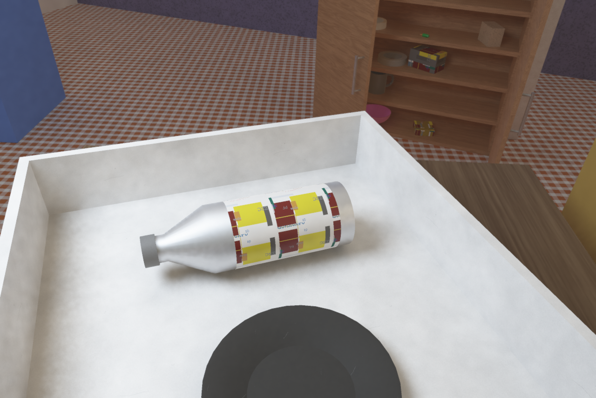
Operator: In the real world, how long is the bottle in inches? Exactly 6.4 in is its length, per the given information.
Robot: 6.4 in
